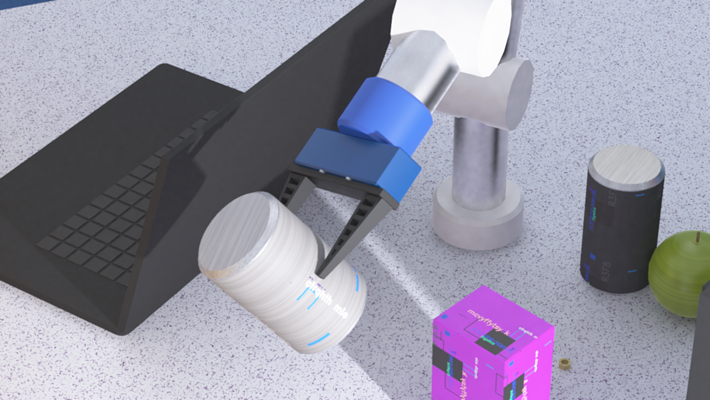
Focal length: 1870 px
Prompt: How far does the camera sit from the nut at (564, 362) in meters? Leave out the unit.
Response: 1.58

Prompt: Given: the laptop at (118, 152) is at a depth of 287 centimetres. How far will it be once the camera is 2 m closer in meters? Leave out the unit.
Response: 0.87

